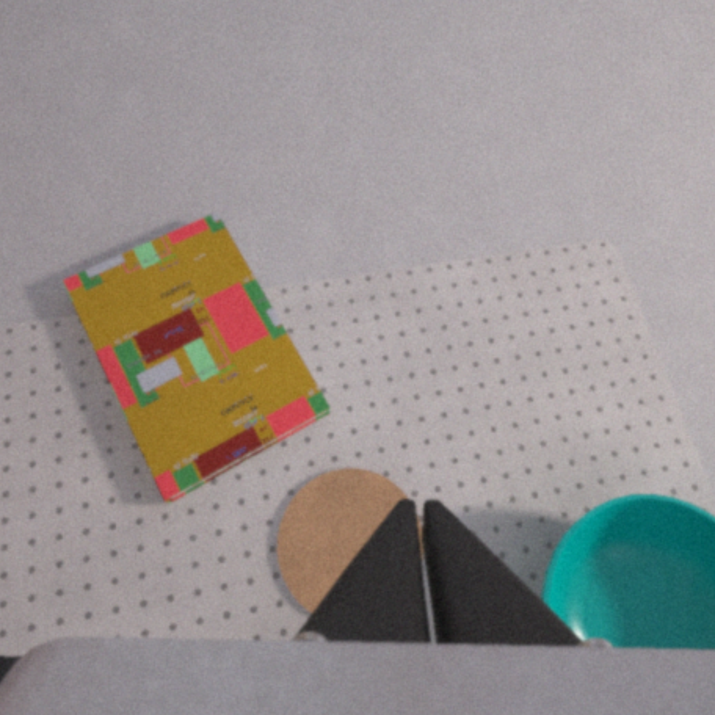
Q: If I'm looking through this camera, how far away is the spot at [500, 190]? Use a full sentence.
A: The camera sees the spot at [500, 190] at a depth of 49.1 cm.
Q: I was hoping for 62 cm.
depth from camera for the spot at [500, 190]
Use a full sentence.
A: Relative to the camera, the spot at [500, 190] sits at a depth of 49.1 cm.
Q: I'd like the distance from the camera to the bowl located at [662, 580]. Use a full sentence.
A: Measured from the camera, the bowl located at [662, 580] is 39.3 cm away.
